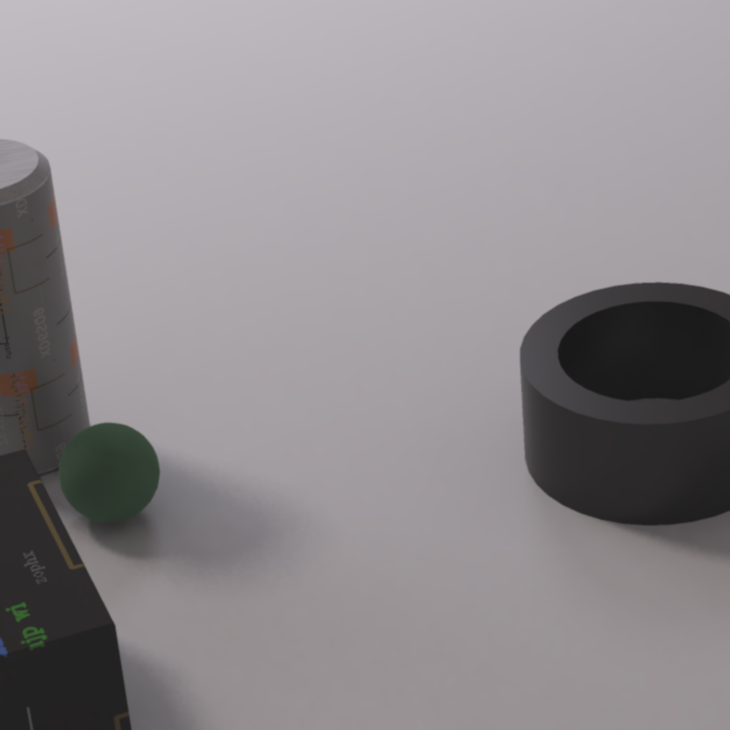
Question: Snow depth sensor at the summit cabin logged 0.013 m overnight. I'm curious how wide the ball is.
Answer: around 0.039 m

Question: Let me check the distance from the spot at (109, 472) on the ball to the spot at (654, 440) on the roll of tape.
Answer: around 0.213 m

